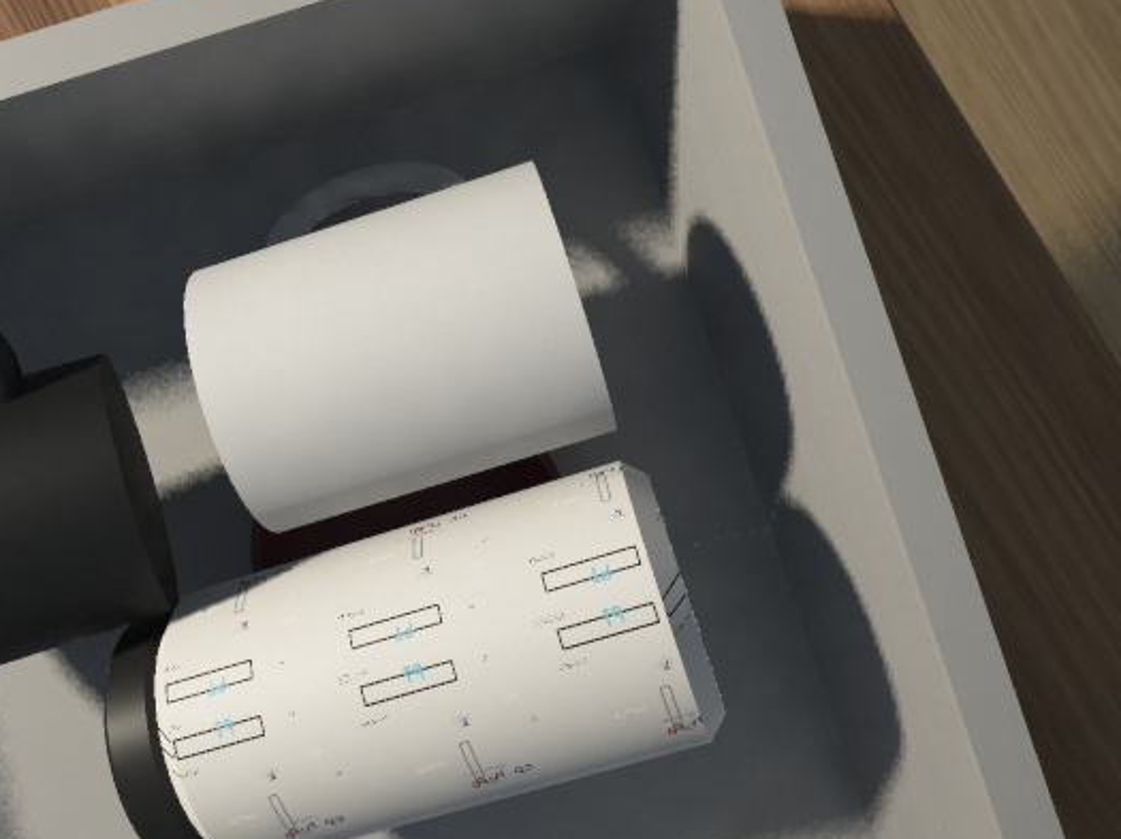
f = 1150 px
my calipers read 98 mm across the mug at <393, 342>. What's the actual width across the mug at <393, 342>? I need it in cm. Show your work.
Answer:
True size = 9.8 cm (as stated)
So the width is 9.8 cm.
